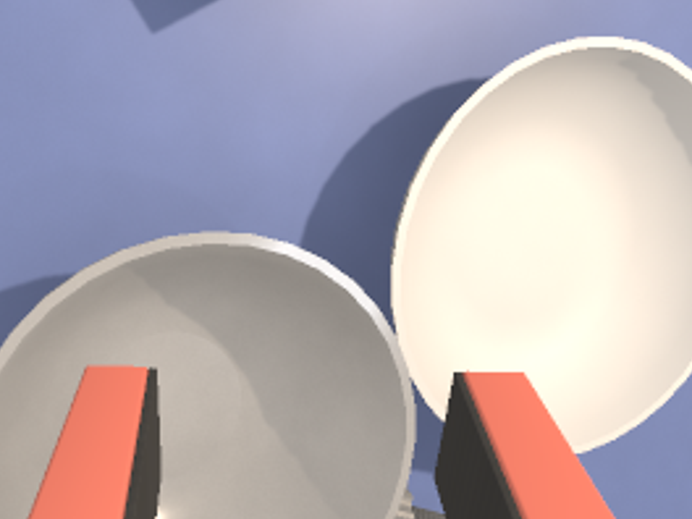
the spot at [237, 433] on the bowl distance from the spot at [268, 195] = 3 inches
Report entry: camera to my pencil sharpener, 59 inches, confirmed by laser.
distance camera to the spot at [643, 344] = 12 inches
